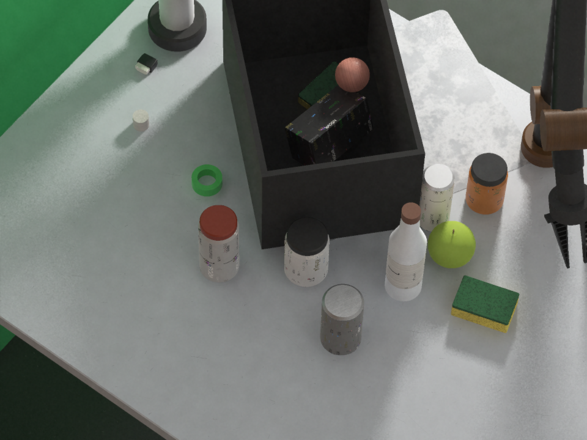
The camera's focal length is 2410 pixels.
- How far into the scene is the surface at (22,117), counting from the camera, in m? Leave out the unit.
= 4.07
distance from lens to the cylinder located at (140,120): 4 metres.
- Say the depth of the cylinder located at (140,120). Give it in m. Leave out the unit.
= 4
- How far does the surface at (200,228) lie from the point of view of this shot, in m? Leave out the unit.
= 3.76
